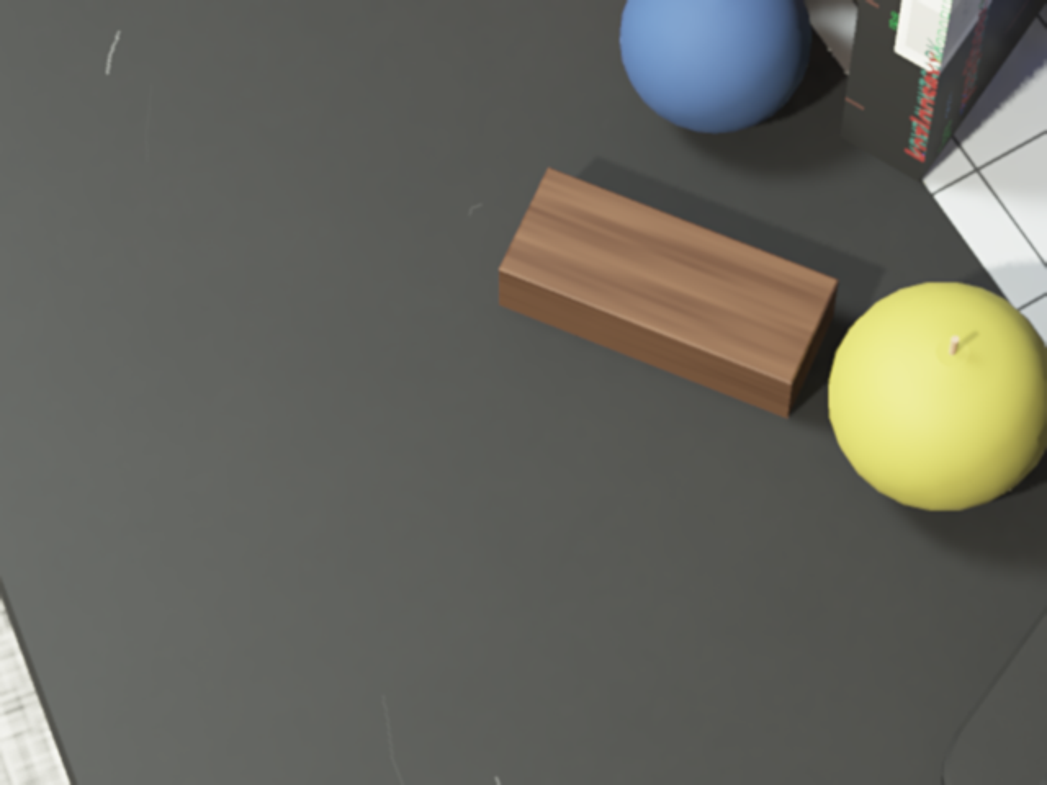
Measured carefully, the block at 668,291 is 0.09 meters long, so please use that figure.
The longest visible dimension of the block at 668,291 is 0.09 meters.
